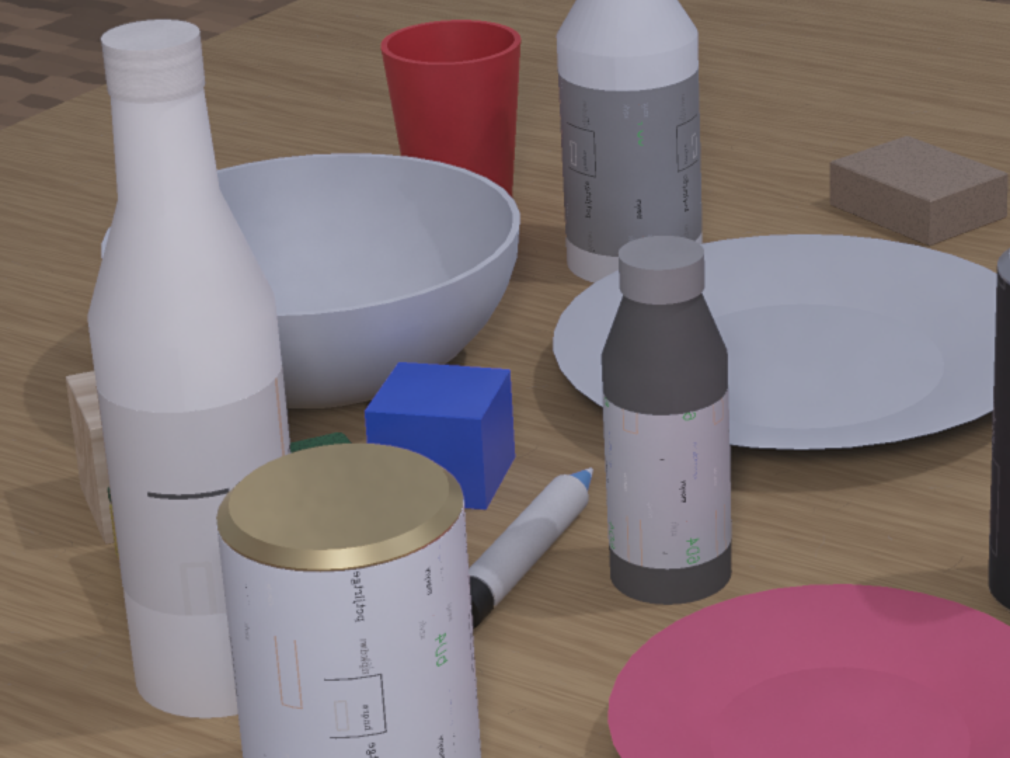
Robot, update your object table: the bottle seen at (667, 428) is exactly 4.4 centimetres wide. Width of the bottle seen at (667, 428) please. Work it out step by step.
True size = 4.4 cm, as given
There's nothing to calculate: the width is 4.4 cm.
